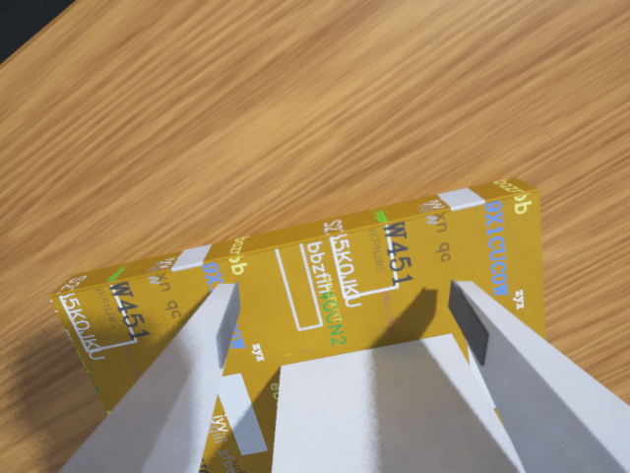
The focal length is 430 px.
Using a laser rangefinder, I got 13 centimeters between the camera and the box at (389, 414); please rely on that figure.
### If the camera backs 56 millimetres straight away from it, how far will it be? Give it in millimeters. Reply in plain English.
That comes to 186 millimetres.

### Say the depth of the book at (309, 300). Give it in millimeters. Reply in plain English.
The range from the camera to the book at (309, 300) is 154 millimetres.

